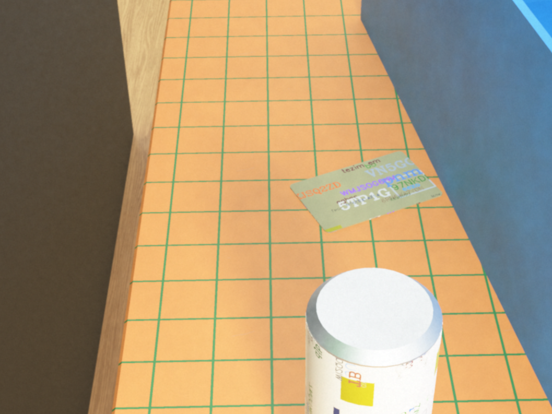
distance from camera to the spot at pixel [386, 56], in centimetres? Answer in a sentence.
It's roughly 77.5 cm from the lens.

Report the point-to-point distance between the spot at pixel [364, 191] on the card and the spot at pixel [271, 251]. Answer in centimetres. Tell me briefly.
roughly 8.3 cm

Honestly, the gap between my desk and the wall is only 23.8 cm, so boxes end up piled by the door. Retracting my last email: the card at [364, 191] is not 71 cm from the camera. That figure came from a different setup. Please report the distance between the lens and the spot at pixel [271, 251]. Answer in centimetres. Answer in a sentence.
The spot at pixel [271, 251] sits about 62.2 cm away.

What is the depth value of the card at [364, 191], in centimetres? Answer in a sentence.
I'd say 66.6 cm.

